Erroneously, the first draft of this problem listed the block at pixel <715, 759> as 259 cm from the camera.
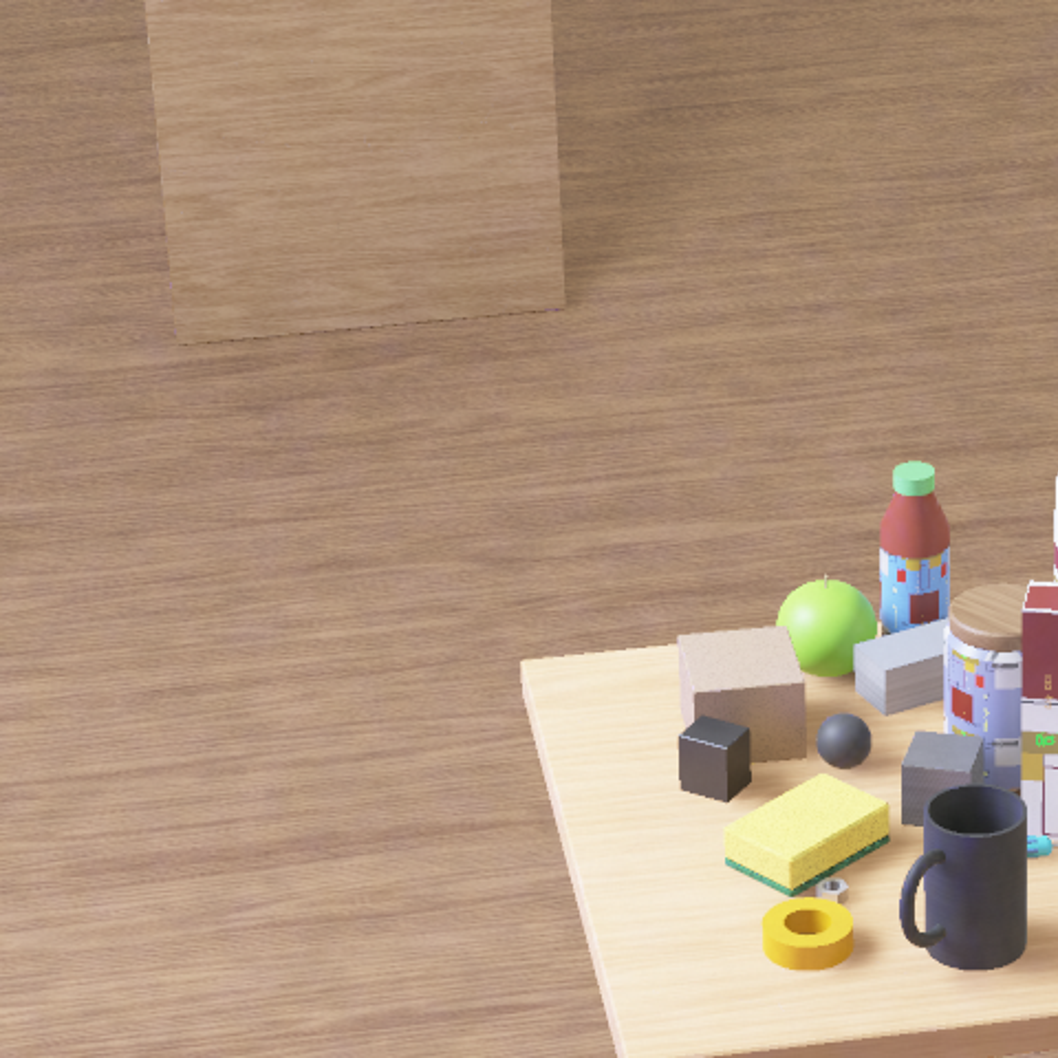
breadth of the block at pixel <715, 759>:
5 cm.
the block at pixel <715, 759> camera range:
300 cm.
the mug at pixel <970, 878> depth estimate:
279 cm.
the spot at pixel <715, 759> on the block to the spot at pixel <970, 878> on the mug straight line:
28 cm.
